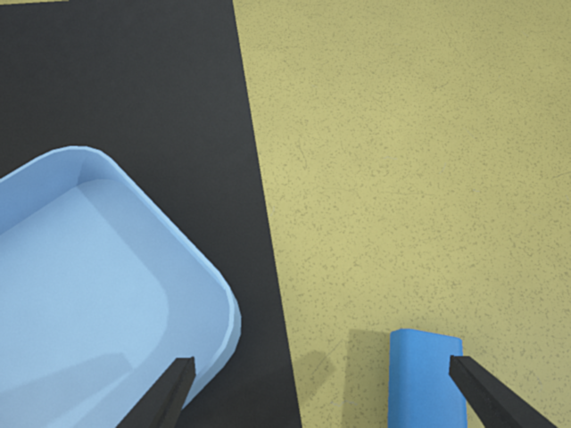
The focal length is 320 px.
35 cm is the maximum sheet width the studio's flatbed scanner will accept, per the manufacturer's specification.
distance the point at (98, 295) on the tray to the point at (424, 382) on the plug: 17.4 cm
